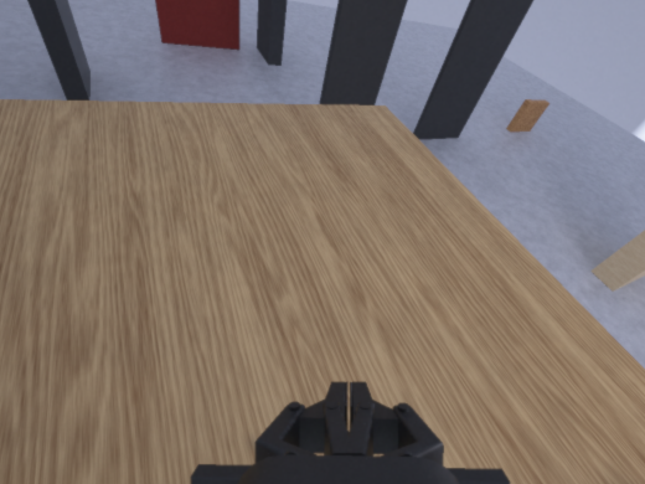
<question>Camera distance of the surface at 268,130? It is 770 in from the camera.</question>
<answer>Roughly 27.7 in. The 770 in figure must have the wrong number or unit.</answer>
